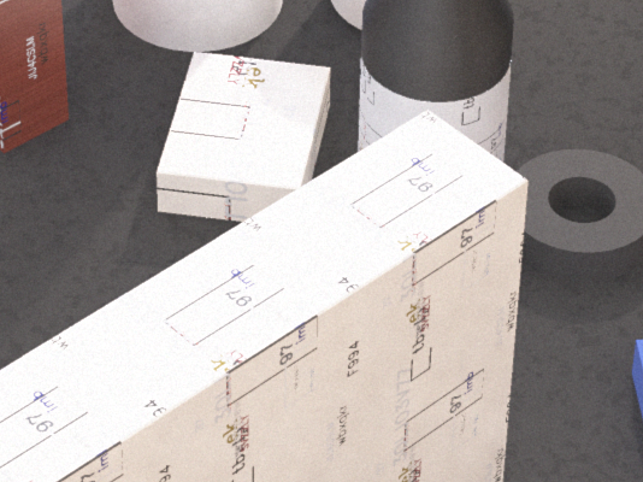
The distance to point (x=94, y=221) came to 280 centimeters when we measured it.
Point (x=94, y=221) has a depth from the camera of 280 centimeters.
